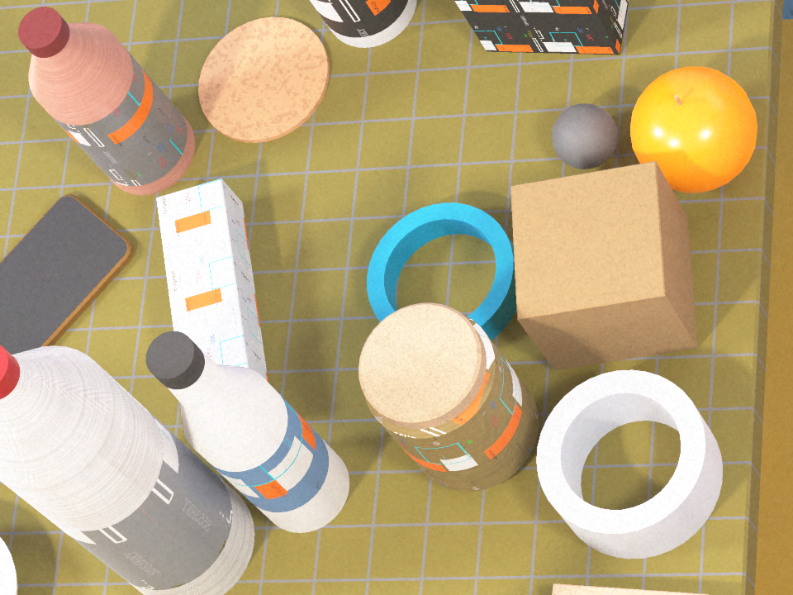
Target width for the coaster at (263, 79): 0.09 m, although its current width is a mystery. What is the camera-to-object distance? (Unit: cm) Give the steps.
True size ≈ 9.4 cm
Opposite edges: (206, 118), (320, 41)
Size in pixels = √((320 - 206)² + (118 - 41)²) = 138 px
Focal length ≈ 3120 px
Depth = focal length · true size / size in pixels = 3120 · 9.4 / 138 = 212.5 cm
